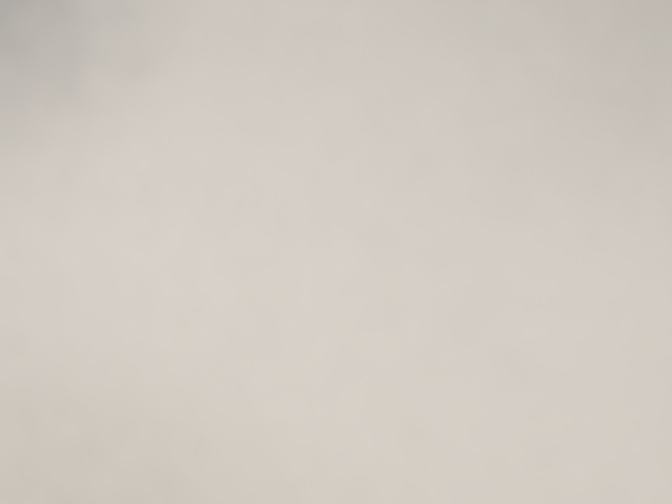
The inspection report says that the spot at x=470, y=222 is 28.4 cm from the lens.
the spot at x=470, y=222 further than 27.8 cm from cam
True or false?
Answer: True
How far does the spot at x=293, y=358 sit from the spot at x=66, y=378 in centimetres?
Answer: 5.8
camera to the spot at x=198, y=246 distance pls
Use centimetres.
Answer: 26.9
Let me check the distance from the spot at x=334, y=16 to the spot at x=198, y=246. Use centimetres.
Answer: 6.4
